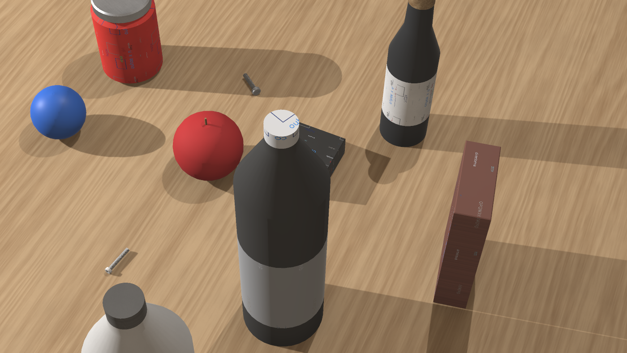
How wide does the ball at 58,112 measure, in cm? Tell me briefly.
Maybe 6.5 cm.
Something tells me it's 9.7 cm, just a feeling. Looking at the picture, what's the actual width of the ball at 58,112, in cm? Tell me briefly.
The ball at 58,112: about 6.5 cm.
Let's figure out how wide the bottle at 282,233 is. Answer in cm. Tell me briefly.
roughly 8.4 cm
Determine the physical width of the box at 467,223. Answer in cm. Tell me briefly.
About 4 cm across.
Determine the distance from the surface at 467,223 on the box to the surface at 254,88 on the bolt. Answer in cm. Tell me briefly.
Close to 41.1 cm.
